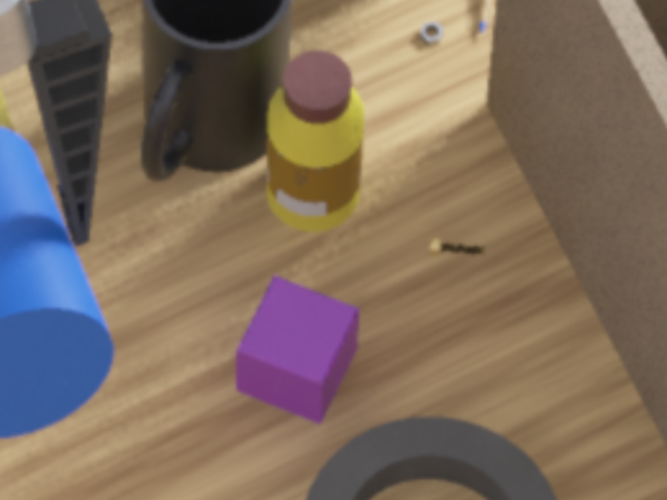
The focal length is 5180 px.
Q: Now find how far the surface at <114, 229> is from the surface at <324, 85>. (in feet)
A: ~0.4 feet
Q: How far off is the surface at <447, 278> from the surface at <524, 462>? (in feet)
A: ~0.4 feet
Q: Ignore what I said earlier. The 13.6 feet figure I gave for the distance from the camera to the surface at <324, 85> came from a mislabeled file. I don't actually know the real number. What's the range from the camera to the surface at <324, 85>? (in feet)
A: ~7.4 feet
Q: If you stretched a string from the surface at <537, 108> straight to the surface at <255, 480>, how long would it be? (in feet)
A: ~0.7 feet
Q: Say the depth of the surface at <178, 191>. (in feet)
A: ~7.7 feet
